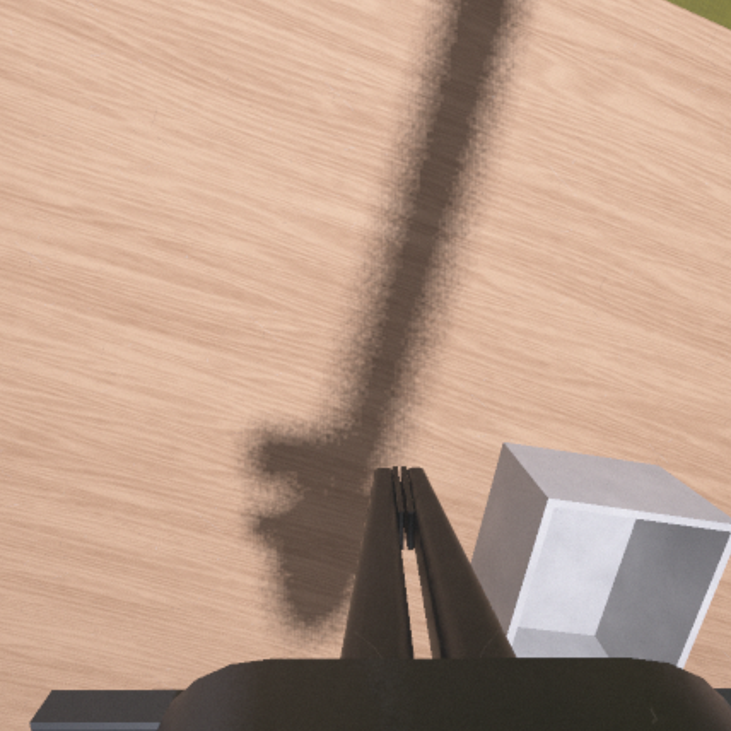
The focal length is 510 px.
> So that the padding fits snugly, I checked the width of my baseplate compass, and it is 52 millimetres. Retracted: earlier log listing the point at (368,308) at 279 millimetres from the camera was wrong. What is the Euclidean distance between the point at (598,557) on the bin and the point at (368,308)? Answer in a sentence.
The direct distance between the point at (598,557) on the bin and the point at (368,308) works out to 270 millimetres.
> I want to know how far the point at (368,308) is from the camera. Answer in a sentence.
Measured from the camera, the point at (368,308) is 344 millimetres away.
